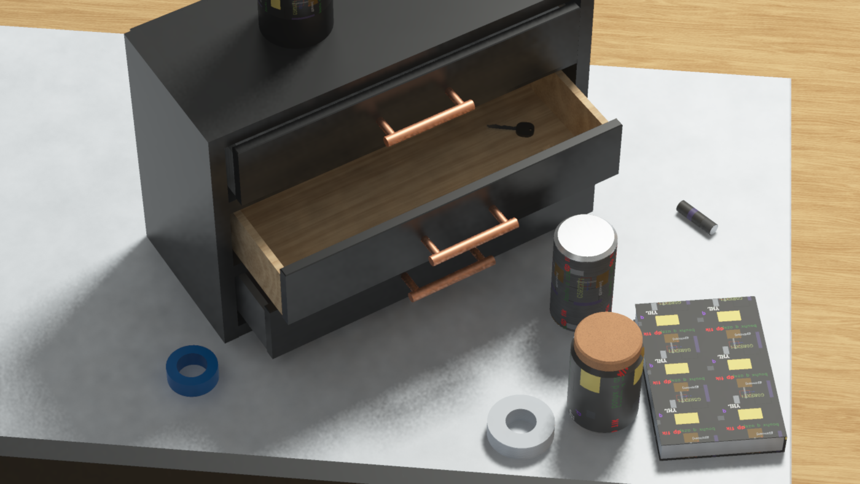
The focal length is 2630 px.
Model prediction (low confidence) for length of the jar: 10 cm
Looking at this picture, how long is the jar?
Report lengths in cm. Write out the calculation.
Depth ~ 266.7 cm
Edge pixels: (601, 432), (610, 312)
Apparent size = sqrt((610 - 601)**2 + (432 - 312)**2) = 120 px
Actual size = depth * apparent size / focal length = 266.7 * 120 / 2630 = 12.2 cm
